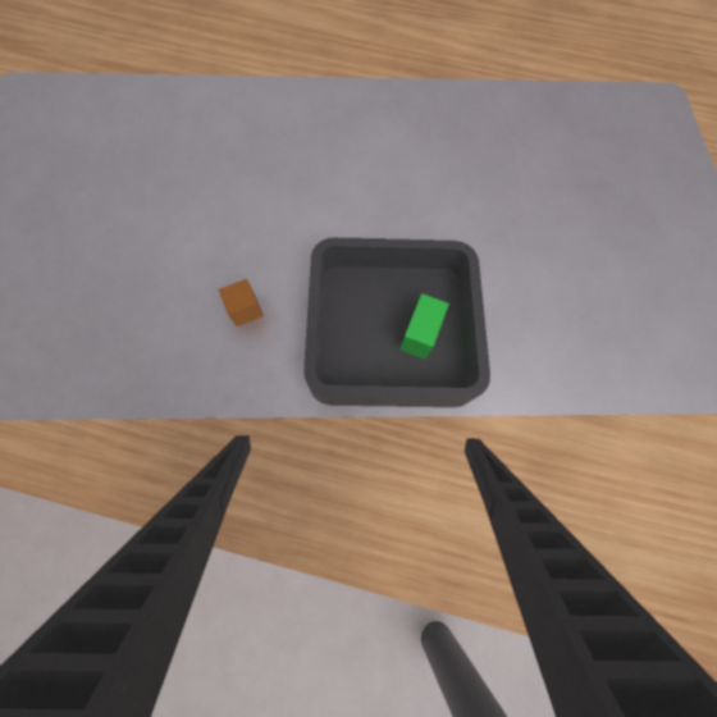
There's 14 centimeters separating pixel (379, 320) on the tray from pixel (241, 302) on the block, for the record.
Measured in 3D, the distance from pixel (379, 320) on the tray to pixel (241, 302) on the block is 14 centimeters.
